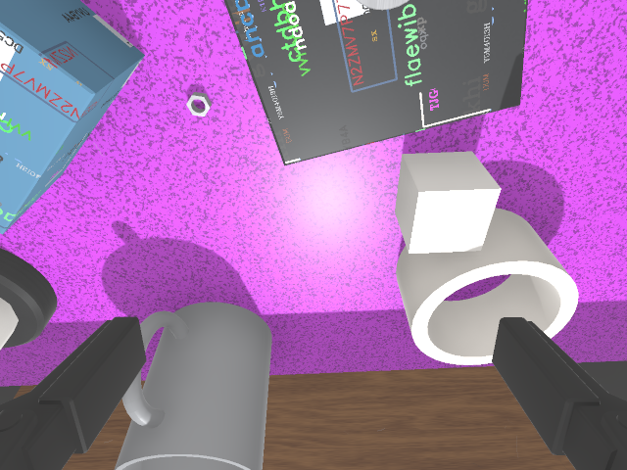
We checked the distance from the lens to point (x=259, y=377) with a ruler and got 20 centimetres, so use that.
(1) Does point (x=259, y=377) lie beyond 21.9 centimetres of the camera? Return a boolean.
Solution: false
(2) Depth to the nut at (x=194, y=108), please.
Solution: 14.4 centimetres from the camera.
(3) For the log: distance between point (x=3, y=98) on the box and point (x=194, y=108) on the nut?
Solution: I get 5.8 centimetres.
